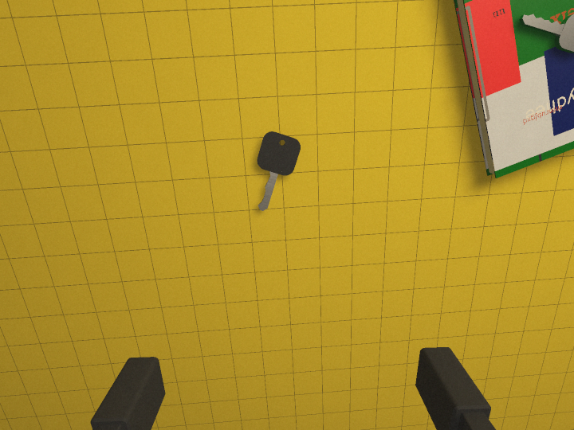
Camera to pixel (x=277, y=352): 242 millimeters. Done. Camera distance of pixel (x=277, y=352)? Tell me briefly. The stated value is 242 millimeters.
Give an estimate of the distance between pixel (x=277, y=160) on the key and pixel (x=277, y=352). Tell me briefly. It comes to 146 millimeters.
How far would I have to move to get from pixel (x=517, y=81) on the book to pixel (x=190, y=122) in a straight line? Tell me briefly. It comes to 188 millimeters.
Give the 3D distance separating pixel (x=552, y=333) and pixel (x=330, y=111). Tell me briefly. 247 millimeters
